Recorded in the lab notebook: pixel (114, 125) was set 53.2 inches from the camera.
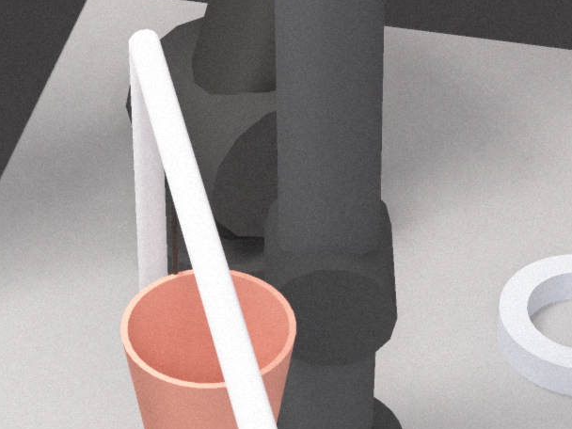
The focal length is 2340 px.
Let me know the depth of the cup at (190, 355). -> Around 34.1 inches.
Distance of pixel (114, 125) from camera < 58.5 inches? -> Yes.
